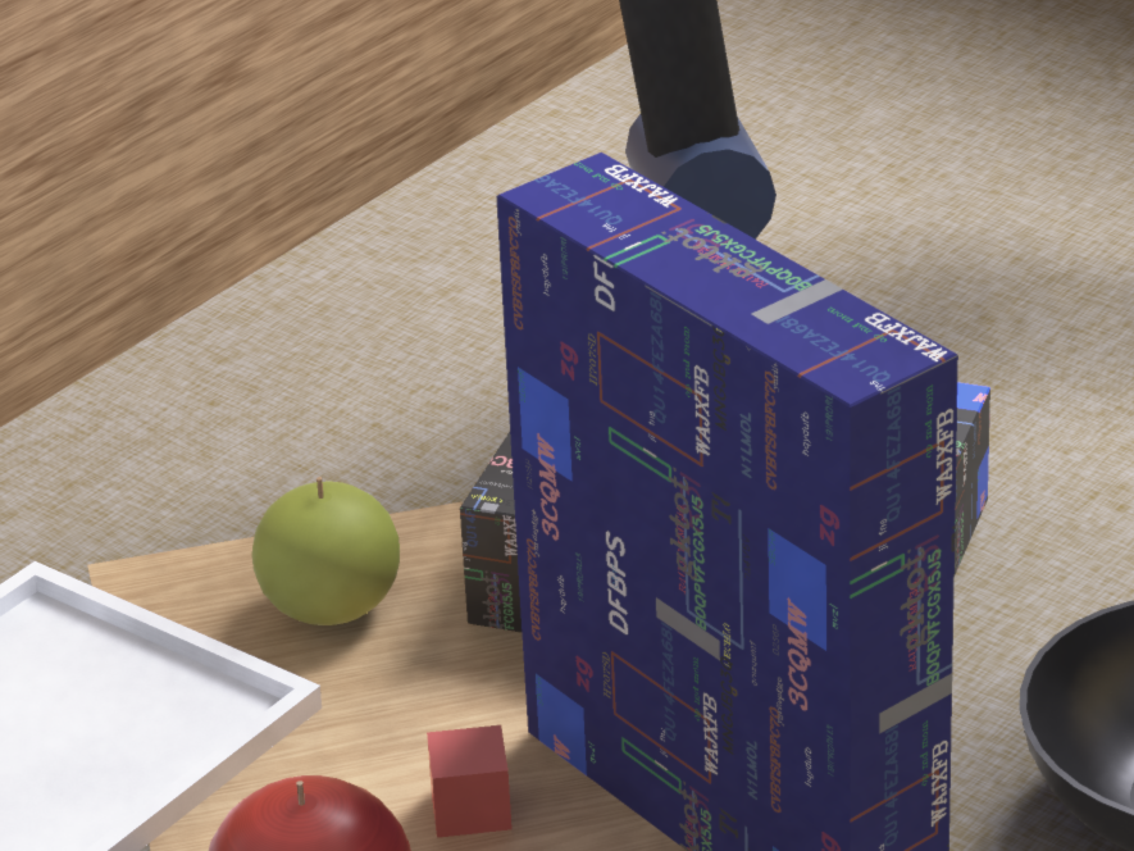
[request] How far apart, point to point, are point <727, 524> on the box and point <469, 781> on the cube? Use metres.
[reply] About 0.19 m
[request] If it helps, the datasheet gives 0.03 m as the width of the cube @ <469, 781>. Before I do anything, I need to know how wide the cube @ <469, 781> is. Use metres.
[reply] 0.03 m
